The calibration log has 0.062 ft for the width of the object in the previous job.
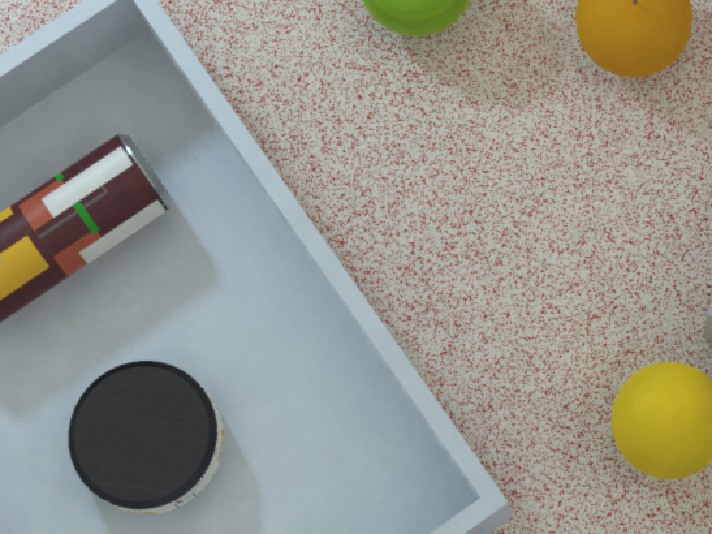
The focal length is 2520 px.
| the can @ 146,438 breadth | 0.3 ft |
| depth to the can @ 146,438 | 4.7 ft |
